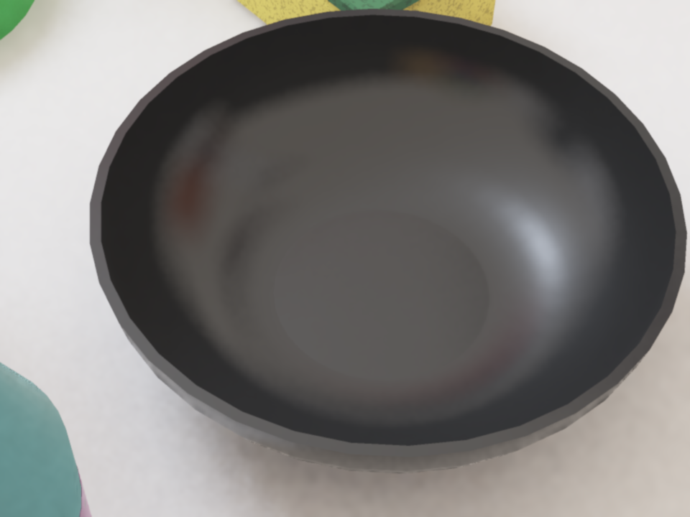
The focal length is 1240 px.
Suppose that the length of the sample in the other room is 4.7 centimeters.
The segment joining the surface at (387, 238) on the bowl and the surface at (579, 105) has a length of 7 centimeters.
